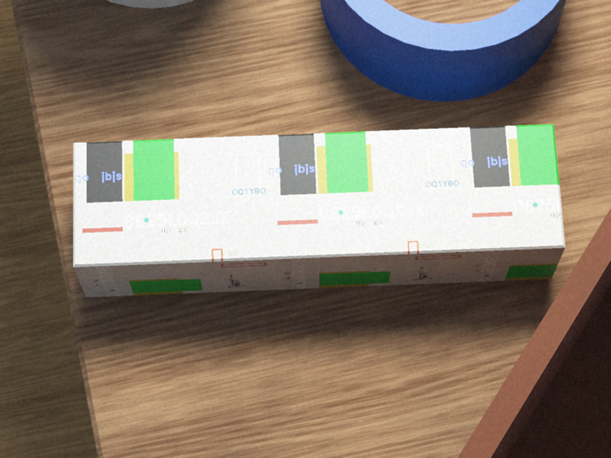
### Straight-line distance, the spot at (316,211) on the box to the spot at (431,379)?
0.08m

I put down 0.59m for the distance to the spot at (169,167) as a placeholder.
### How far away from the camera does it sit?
0.64m

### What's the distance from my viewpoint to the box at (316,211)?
0.63m

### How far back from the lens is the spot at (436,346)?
0.66m

